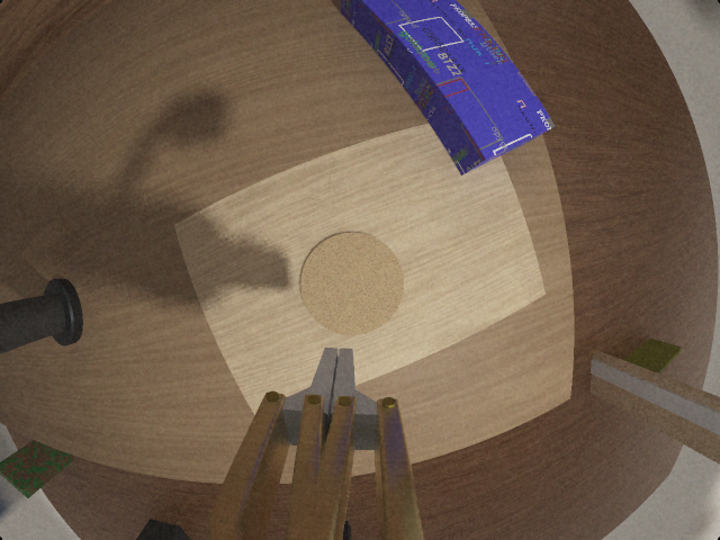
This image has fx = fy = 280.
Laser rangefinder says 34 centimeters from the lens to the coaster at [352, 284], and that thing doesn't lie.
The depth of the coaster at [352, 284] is 34 centimeters.
